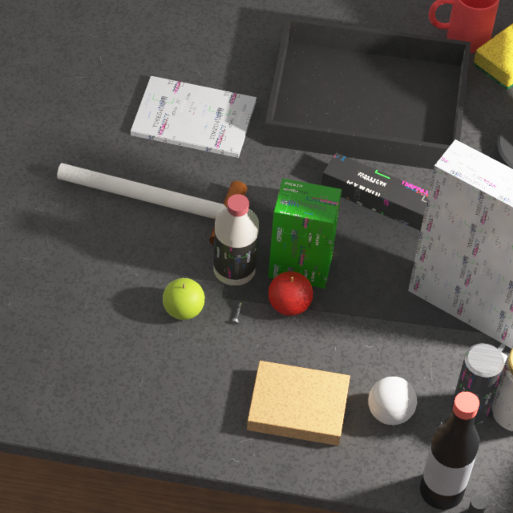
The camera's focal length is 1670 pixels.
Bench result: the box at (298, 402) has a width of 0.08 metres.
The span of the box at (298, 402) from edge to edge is 0.08 metres.
